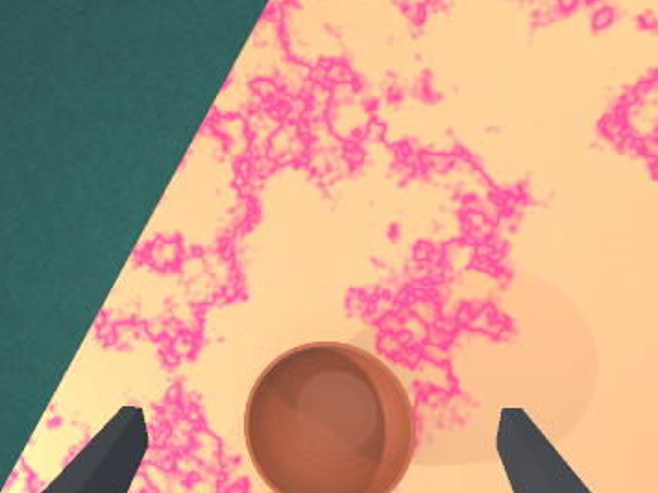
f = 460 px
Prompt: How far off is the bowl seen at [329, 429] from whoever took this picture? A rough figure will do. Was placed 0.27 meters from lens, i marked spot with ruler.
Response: 0.27 meters.

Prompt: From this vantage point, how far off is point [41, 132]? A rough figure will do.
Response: ~0.98 meters.

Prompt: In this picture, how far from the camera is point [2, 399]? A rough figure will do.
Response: ~0.94 meters.

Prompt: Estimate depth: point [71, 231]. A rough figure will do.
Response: ~0.95 meters.

